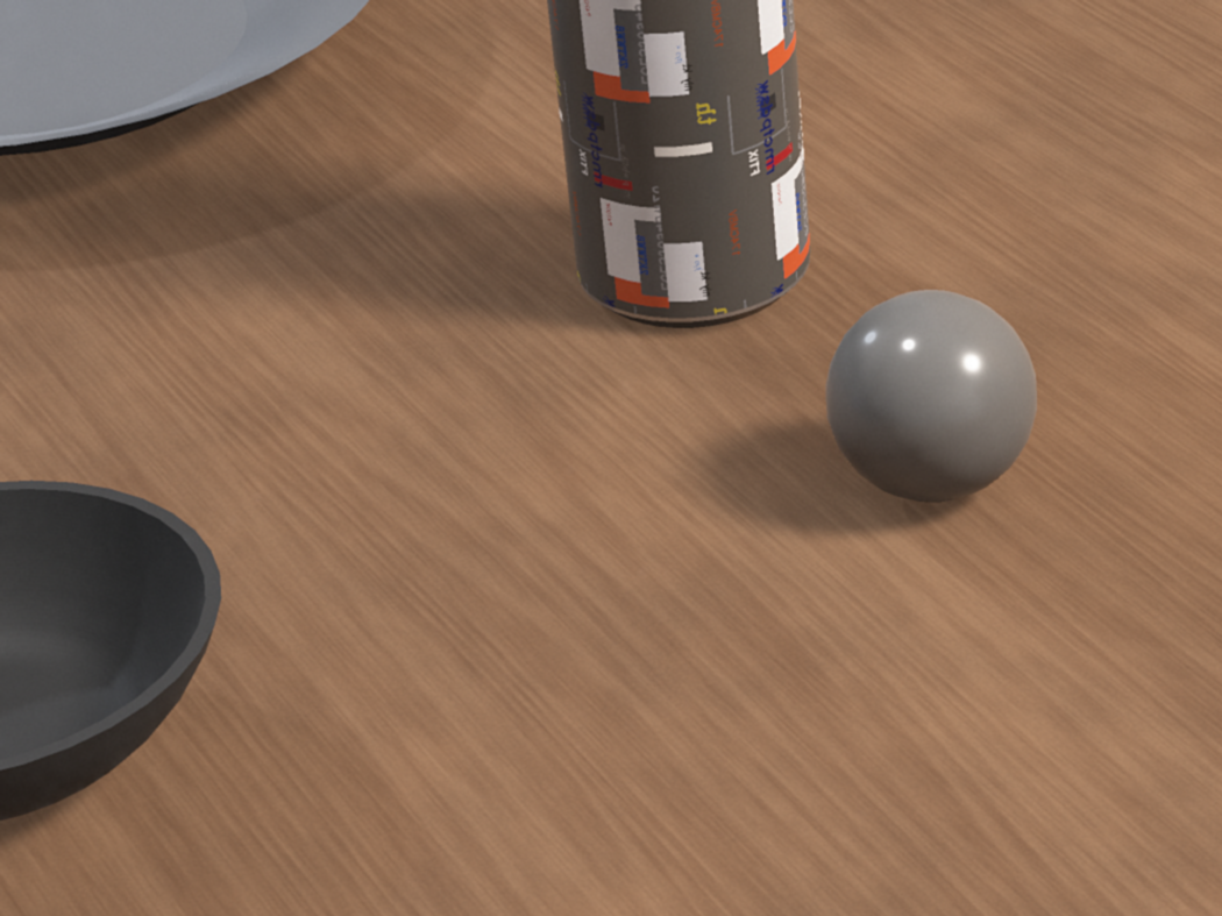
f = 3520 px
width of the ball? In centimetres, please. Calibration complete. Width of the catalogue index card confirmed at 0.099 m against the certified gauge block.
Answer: 4.2 cm
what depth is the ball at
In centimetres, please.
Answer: 69 cm
